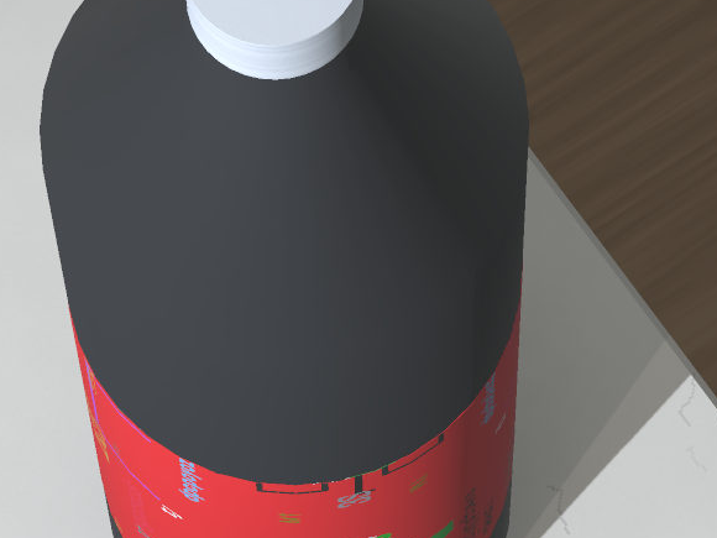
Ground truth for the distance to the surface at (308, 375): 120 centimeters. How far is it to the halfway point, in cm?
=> 60 centimeters
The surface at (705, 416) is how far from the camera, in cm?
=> 147.7 centimeters
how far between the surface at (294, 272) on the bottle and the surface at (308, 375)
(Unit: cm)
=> 3.7 centimeters
